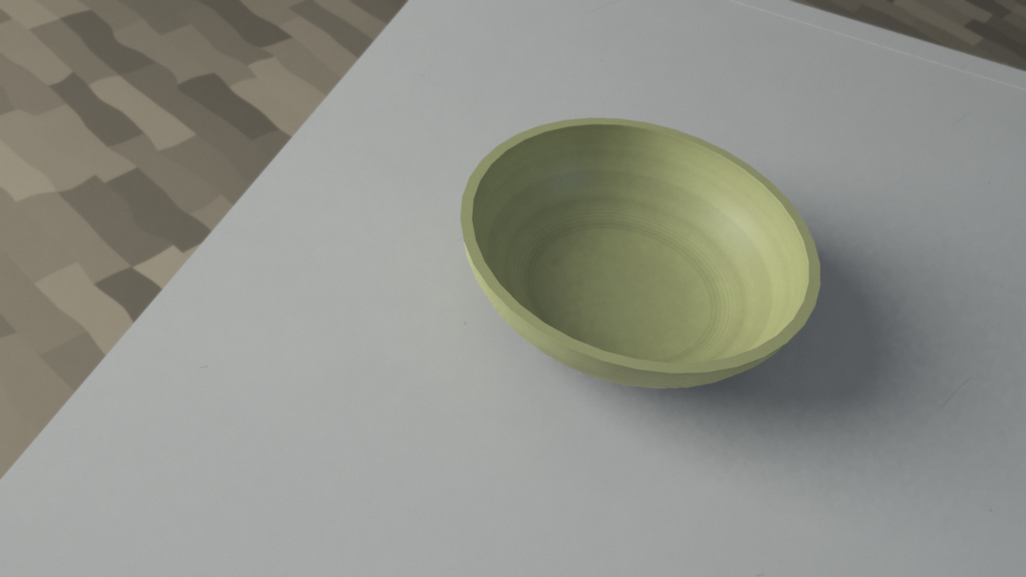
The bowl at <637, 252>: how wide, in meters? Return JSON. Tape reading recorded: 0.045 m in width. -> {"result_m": 0.045}
